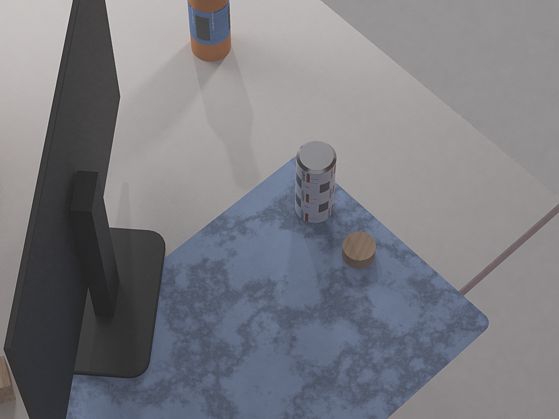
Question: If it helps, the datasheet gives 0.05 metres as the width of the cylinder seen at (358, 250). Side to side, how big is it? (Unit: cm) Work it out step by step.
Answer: Physical span: about 5.0 cm (from the question)
So the width is 5.0 cm.
